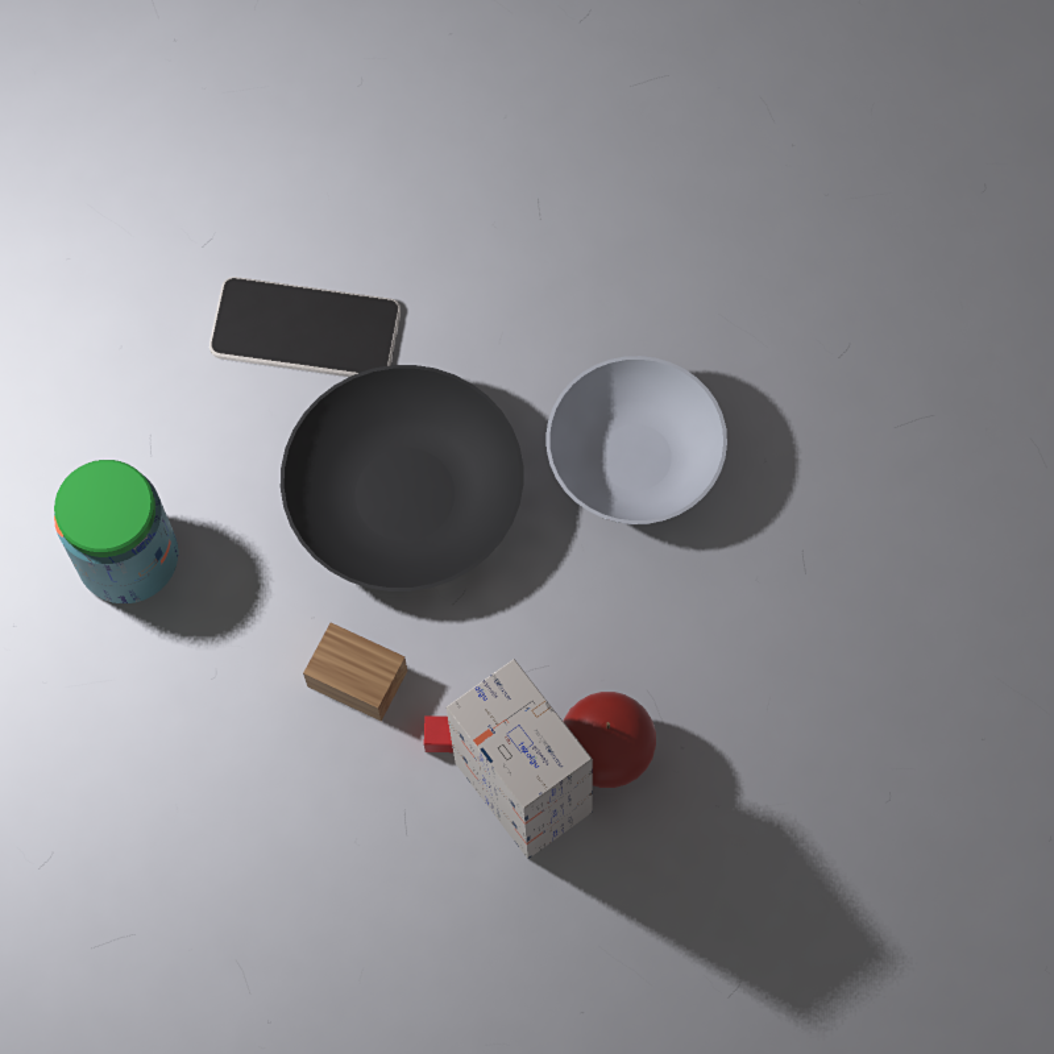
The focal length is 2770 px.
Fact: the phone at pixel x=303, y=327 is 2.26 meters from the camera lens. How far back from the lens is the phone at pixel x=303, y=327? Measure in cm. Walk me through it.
Depth = 226.0 cm (given)
No estimate is needed, so the answer is 226.0 cm.
